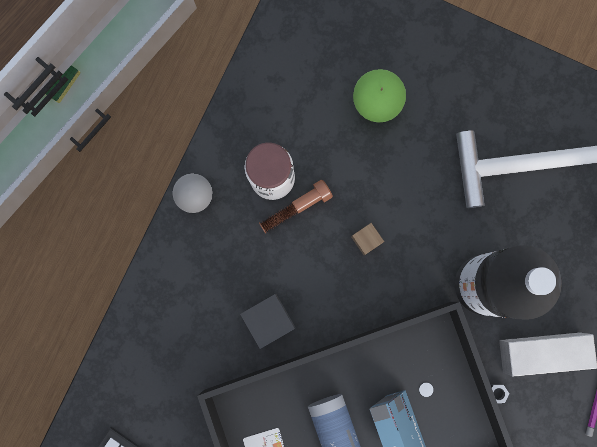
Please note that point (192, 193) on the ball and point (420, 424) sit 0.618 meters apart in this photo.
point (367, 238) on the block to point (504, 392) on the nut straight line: 0.392 meters
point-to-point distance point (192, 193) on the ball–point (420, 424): 0.618 meters
